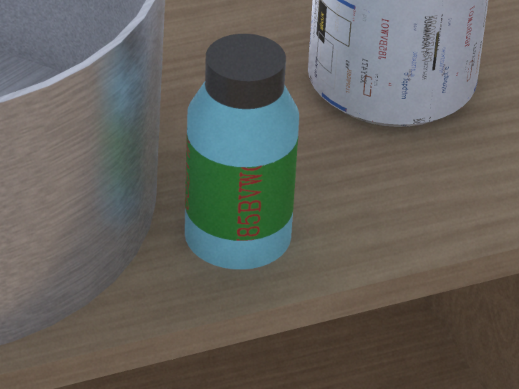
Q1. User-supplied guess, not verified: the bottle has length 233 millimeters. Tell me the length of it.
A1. 94 millimeters.

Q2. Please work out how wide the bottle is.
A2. 42 millimeters.

